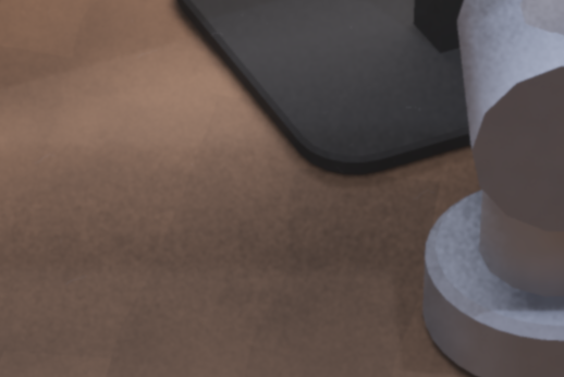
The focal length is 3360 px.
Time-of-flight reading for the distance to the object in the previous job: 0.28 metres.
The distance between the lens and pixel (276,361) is 1.31 metres.
